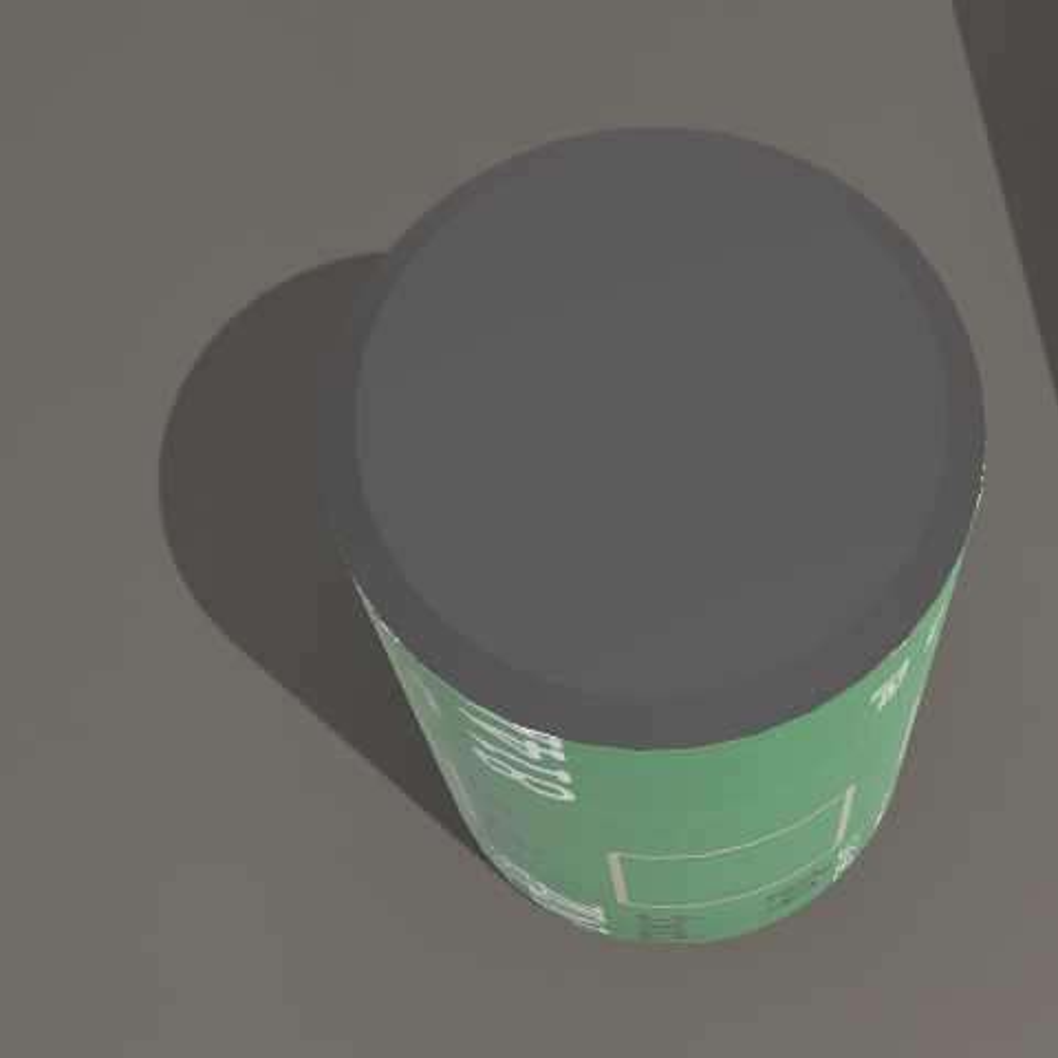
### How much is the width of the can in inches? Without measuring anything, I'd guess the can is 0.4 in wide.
2.5

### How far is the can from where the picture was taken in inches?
9.4

